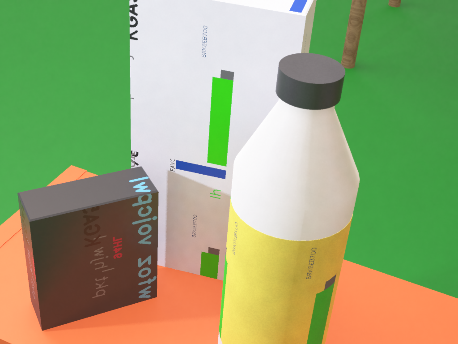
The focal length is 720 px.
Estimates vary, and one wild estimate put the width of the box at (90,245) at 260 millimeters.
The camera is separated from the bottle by 330 millimeters.
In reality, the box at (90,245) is 77 millimeters wide.
